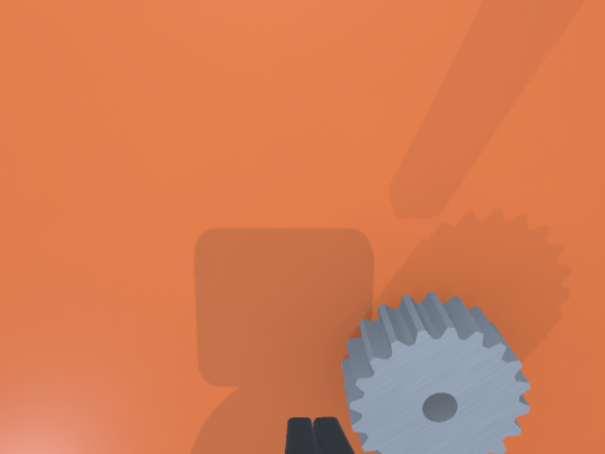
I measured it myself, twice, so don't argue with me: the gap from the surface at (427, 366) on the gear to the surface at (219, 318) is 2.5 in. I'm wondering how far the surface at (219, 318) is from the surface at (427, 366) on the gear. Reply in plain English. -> I get 2.5 in.
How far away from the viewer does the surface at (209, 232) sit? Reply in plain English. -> 7.1 in.
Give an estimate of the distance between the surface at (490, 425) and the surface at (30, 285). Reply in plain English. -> Straight line: 5.6 in.
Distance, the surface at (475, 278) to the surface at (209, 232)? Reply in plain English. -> It comes to 3.2 in.
